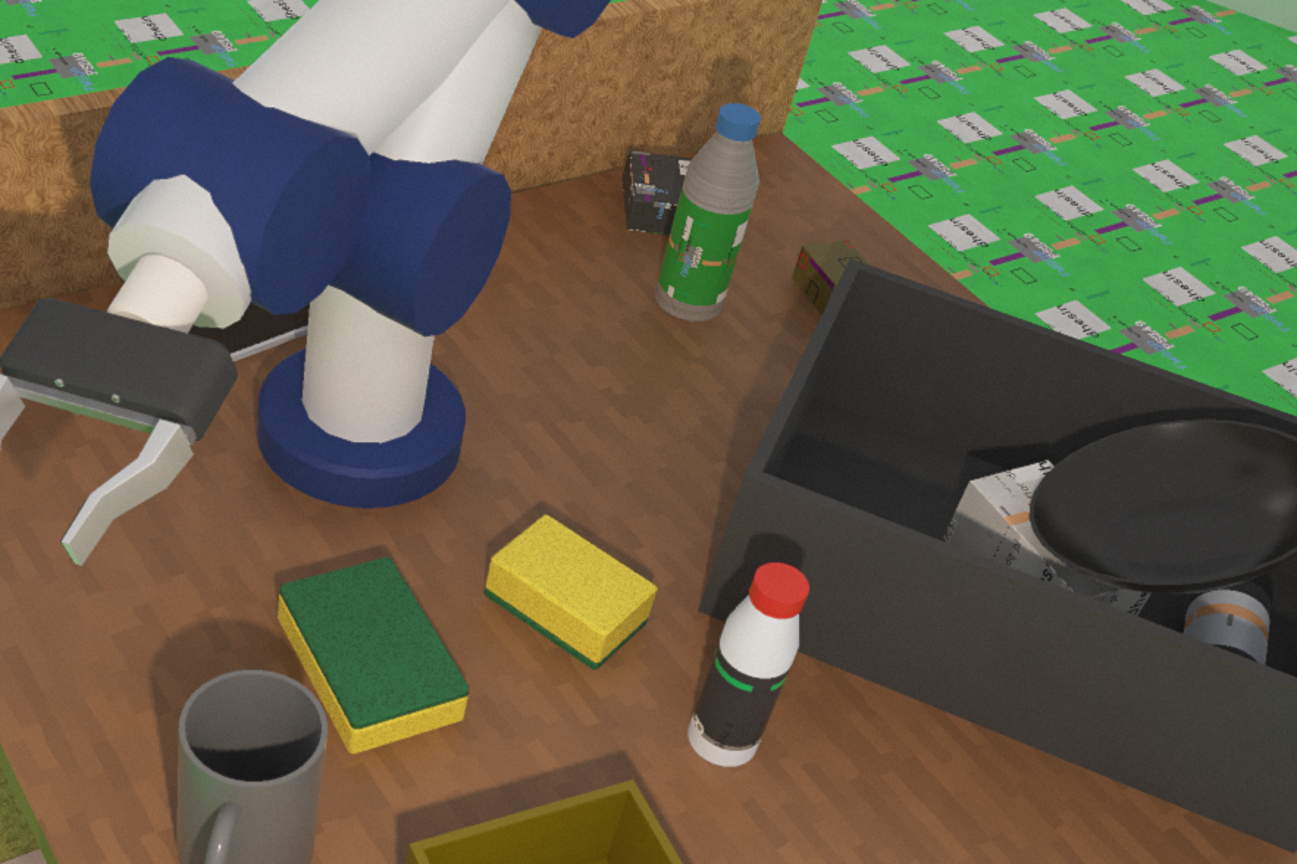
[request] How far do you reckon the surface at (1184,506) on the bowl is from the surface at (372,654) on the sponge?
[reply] 0.523 metres
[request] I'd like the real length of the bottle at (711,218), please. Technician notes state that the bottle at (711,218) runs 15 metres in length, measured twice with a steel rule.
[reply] About 0.17 metres, going by the photo. Is 15 metres a typo?
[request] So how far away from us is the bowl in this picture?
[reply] 1.054 metres
